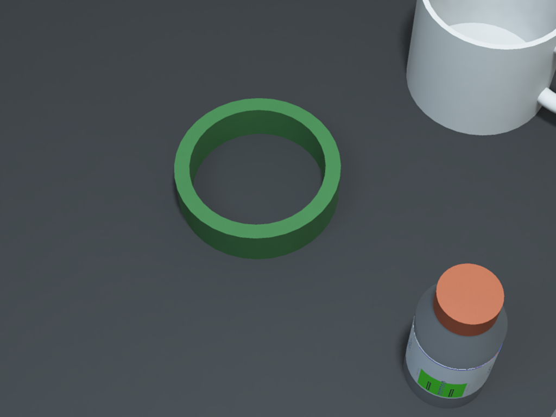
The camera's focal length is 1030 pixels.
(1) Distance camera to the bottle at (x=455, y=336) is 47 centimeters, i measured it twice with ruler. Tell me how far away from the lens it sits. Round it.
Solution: 47 centimeters
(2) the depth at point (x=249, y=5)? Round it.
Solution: about 67 centimeters
